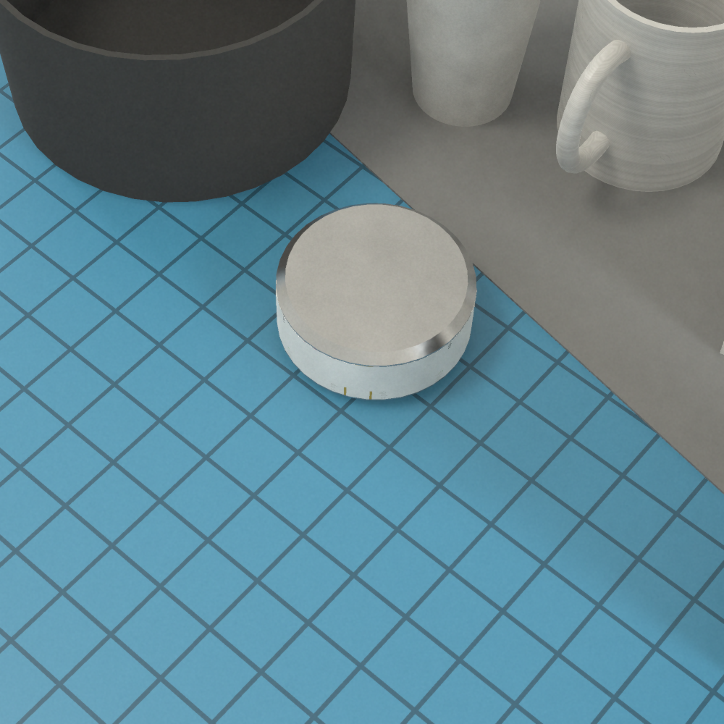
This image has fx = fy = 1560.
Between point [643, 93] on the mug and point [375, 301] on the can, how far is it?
approximately 150 millimeters
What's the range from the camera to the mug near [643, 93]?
approximately 674 millimeters
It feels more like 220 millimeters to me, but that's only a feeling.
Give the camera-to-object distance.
approximately 674 millimeters
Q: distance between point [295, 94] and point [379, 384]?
approximately 139 millimeters
